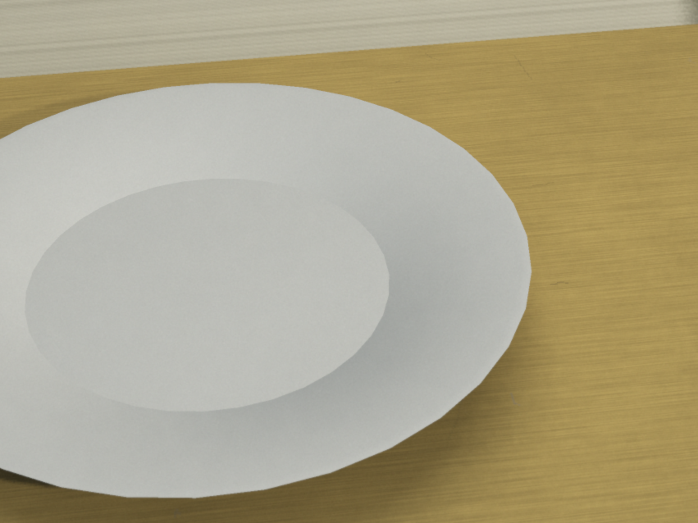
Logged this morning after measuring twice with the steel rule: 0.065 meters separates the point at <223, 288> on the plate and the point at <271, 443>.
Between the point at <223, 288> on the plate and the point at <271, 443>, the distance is 0.065 meters.
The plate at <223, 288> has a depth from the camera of 0.351 meters.
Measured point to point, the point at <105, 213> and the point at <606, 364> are 0.146 meters apart.
